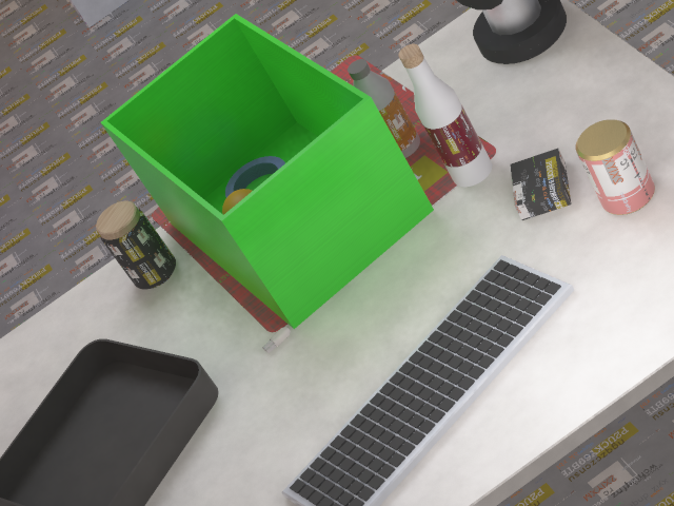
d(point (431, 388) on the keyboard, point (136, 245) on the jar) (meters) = 0.57
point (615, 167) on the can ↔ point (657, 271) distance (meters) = 0.15
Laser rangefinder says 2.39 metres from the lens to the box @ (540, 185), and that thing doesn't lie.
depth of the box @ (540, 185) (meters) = 2.39
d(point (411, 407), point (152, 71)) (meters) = 2.19
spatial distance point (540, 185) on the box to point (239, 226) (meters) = 0.4
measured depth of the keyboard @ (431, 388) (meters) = 2.24
